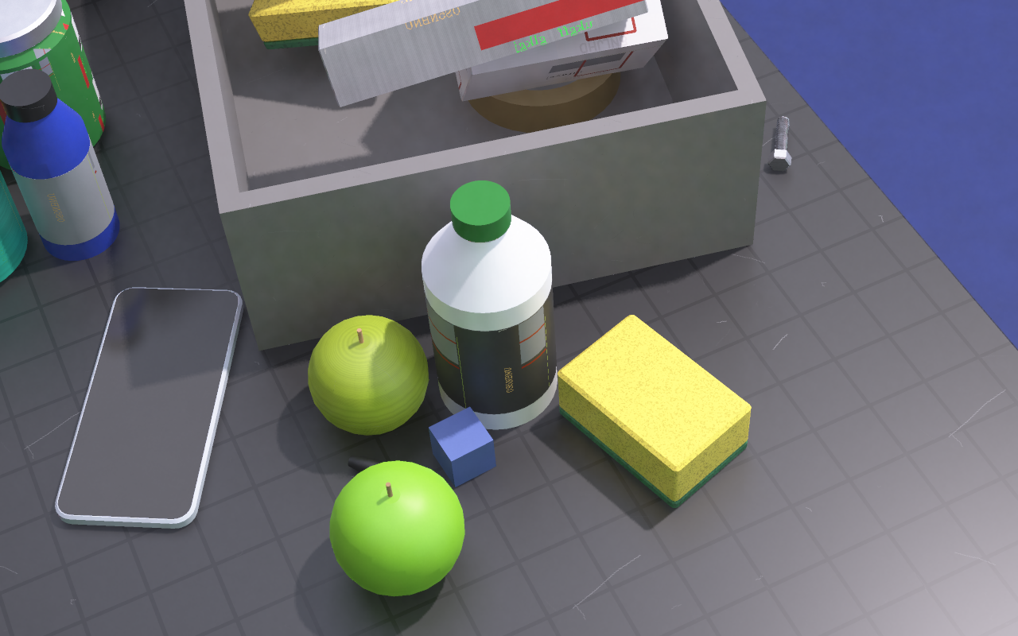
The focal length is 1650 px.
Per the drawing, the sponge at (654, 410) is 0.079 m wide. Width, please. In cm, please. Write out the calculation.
Physical size: about 7.9 cm (your figure)
There's nothing to calculate: the width is 7.9 cm.
